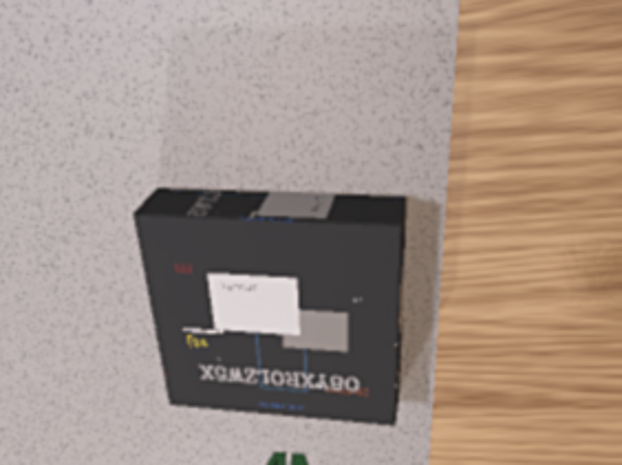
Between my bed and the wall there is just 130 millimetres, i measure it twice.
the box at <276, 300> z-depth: 269 millimetres
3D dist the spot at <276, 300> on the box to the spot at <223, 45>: 95 millimetres
